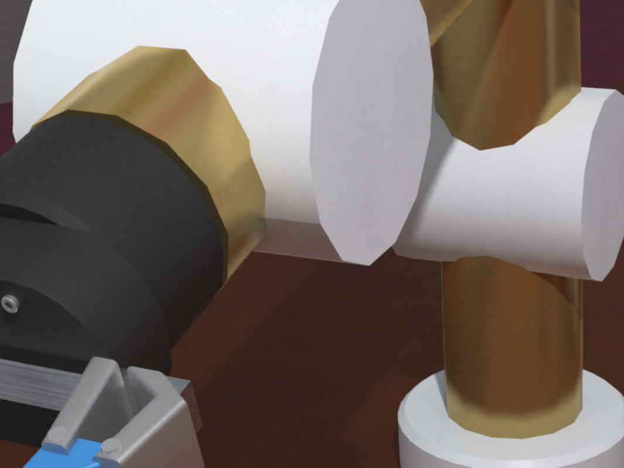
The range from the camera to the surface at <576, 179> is 74.2 centimeters.
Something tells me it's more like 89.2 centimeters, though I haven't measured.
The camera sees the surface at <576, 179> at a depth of 74.2 centimeters.
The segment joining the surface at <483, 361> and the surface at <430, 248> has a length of 6.6 centimeters.
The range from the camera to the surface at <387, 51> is 49.4 centimeters.
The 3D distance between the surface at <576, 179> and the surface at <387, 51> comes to 27 centimeters.
